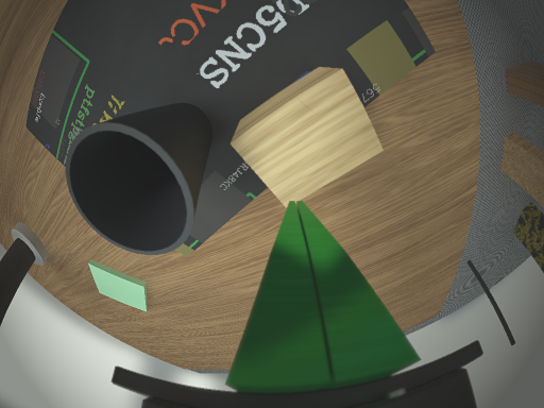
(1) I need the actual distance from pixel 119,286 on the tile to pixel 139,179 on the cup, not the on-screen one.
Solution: About 246 mm apart.
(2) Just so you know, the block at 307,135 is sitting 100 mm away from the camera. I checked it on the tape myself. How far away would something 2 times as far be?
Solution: Going by the figure you gave, it's 200 mm.
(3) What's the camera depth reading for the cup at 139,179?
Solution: 119 mm from the camera.
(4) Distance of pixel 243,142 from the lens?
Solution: The camera is 101 mm from pixel 243,142.
